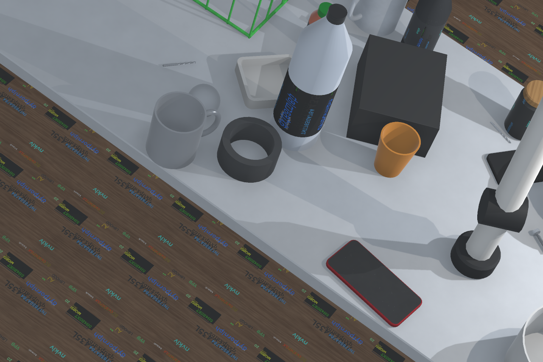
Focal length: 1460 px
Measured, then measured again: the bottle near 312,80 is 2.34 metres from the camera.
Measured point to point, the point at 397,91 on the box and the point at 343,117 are 0.11 metres apart.
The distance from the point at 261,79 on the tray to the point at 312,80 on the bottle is 0.24 metres.
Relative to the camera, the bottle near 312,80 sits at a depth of 2.34 metres.
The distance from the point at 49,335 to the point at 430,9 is 1.03 metres.
